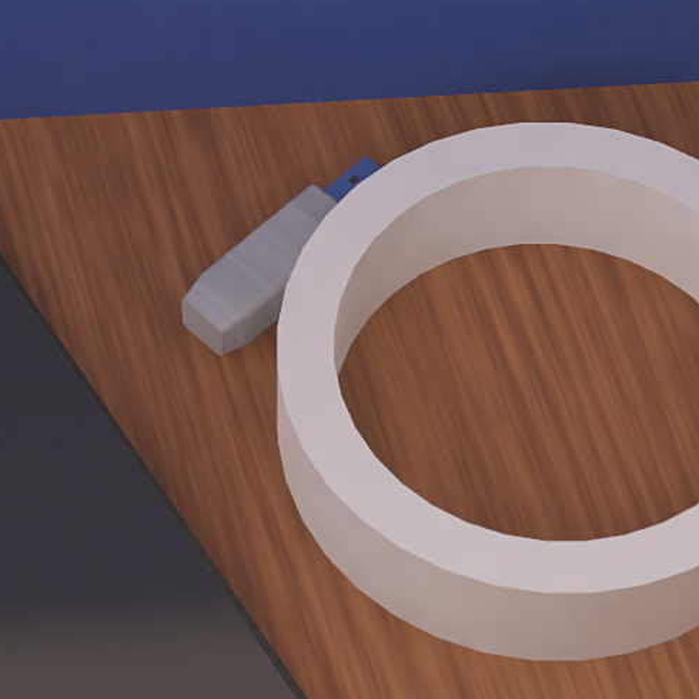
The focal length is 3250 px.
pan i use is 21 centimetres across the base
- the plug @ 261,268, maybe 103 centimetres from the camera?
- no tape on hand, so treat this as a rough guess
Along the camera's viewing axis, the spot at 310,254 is 56 centimetres out.
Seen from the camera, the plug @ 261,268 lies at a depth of 58 centimetres.
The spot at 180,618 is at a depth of 54 centimetres.
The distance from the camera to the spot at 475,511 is 56 centimetres.
